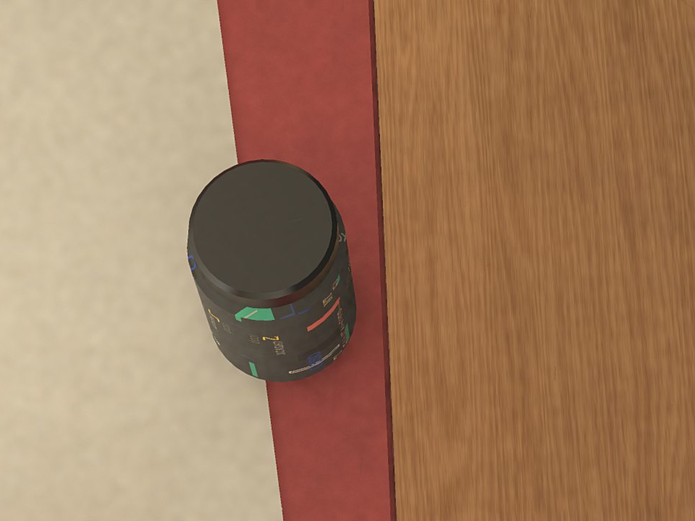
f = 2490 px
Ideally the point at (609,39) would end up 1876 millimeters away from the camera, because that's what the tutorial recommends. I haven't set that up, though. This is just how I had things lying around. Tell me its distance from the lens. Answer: 1852 millimeters
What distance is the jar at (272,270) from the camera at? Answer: 958 millimeters
